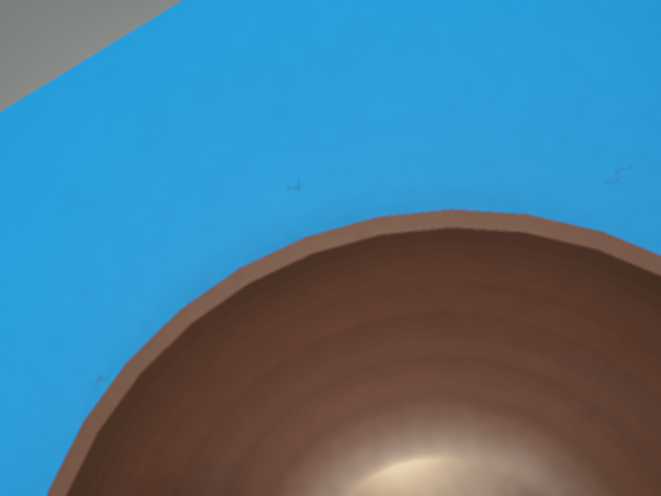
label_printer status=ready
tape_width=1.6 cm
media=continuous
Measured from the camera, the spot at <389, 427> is 13.9 cm away.
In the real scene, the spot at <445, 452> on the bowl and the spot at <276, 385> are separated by 3.6 cm, point to point.
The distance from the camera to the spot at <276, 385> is 13.2 cm.
